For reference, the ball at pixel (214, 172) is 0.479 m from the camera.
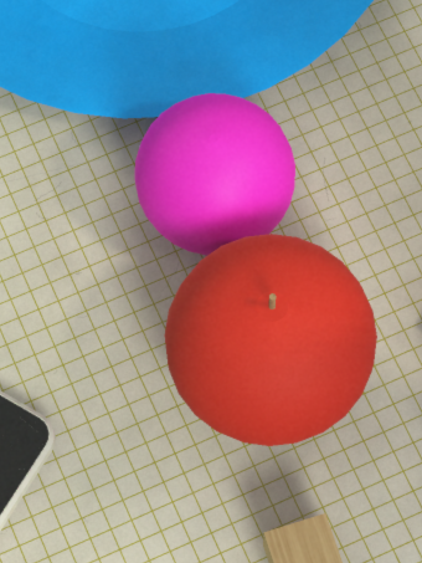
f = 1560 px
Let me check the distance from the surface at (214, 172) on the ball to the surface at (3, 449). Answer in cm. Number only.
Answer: 11
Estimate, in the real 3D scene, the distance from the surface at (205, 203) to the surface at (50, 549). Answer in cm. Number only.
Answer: 11.9
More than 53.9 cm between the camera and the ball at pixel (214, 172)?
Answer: nope
